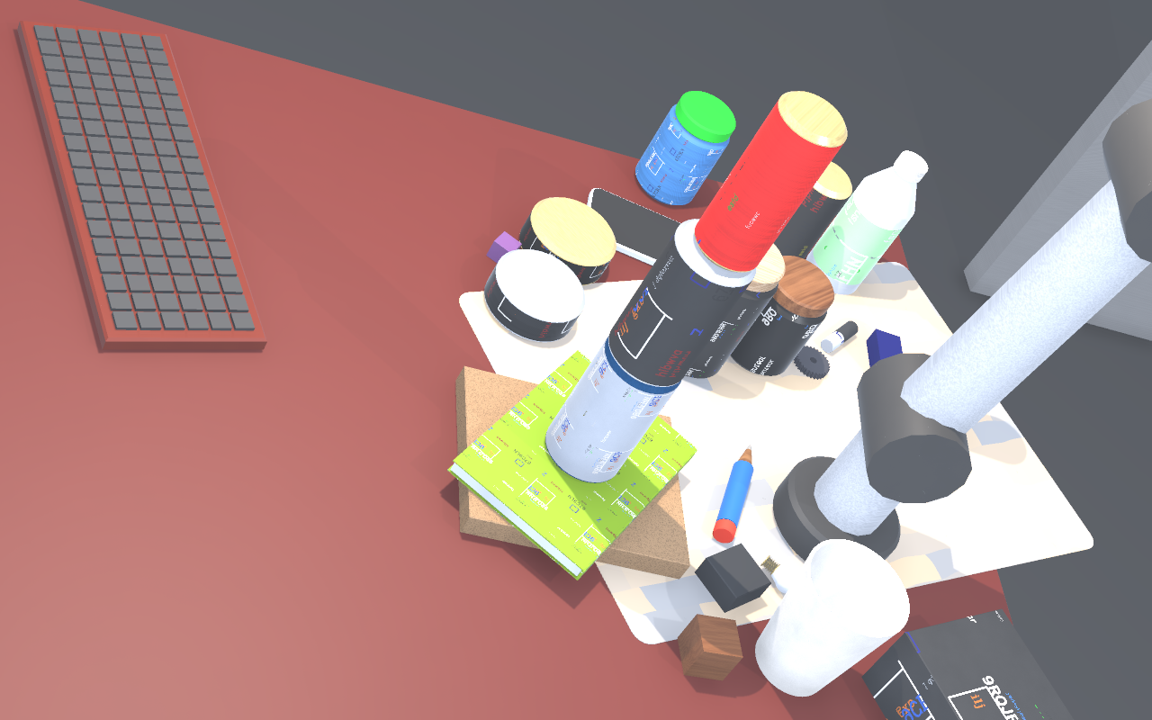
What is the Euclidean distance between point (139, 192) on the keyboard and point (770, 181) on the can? 0.54 m
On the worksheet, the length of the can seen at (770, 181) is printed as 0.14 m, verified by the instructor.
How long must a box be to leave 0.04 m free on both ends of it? 0.22 m
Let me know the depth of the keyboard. 1.51 m
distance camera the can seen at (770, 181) 1.26 m
